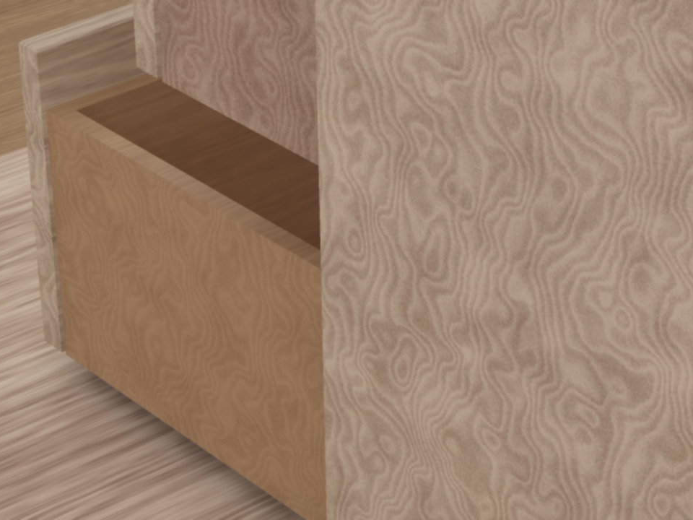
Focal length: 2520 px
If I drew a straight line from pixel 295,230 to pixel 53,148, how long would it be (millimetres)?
135 mm

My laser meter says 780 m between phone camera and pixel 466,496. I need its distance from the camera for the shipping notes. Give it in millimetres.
I think there's been a mix-up: it looks like 782 mm, not 780 m.

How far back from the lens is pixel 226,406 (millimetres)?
915 mm

